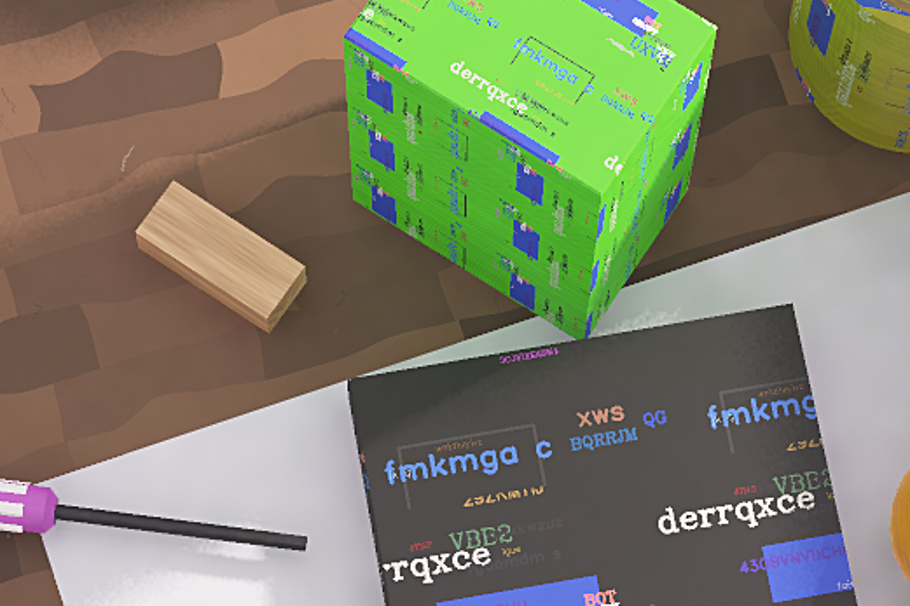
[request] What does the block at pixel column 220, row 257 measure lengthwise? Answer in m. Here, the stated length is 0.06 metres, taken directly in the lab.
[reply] 0.06 metres
